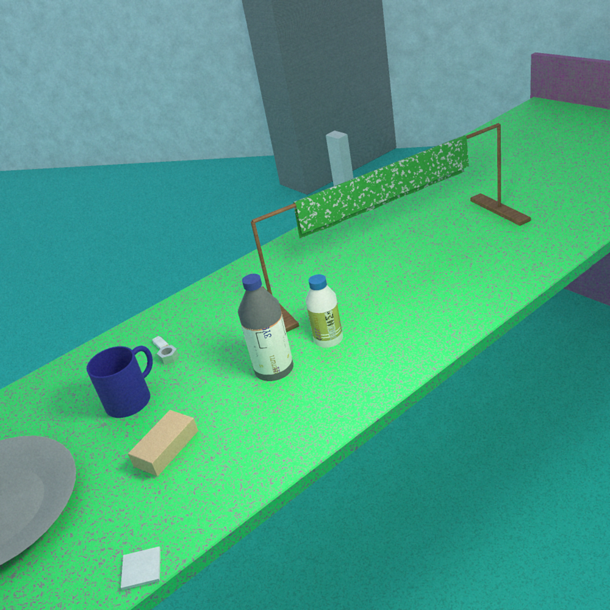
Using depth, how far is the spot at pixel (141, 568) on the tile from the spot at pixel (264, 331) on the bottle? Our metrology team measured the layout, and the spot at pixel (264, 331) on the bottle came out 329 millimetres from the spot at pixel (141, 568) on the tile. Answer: 329 millimetres
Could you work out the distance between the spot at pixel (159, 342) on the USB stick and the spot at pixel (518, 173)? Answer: about 779 millimetres
